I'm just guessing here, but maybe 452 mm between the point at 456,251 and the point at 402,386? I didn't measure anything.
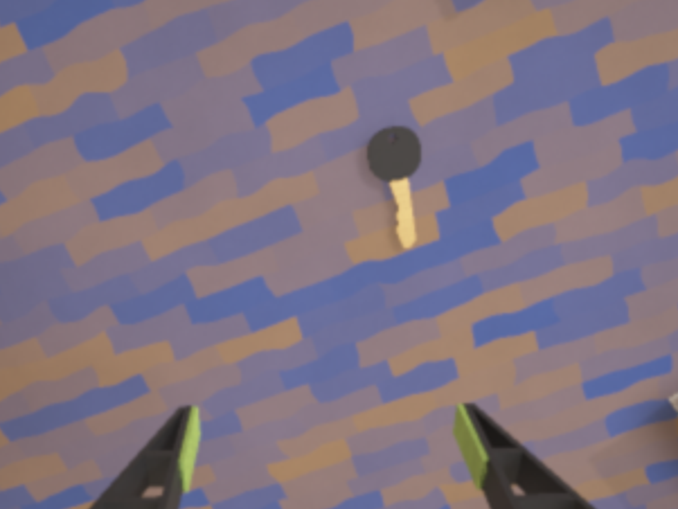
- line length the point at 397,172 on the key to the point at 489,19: 72 mm.
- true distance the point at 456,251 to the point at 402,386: 76 mm.
